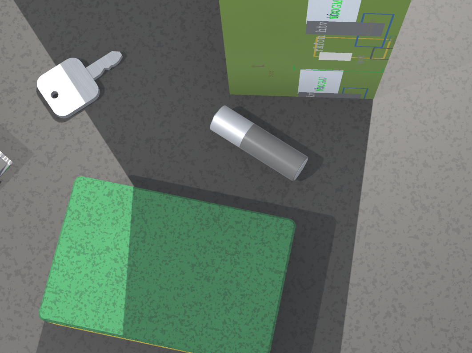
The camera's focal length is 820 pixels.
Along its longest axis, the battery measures 5.1 cm.
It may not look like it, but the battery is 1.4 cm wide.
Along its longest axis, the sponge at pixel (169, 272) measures 10.6 cm.
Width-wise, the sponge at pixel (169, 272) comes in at 6.9 cm.
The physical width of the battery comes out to 1.4 cm.
